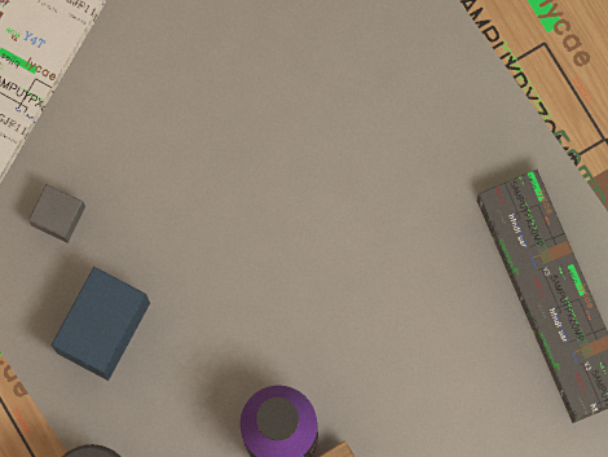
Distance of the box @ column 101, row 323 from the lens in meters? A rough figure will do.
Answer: 2.6 m
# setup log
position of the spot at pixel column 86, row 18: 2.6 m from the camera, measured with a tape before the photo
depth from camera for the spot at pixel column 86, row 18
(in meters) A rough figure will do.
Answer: 2.6 m
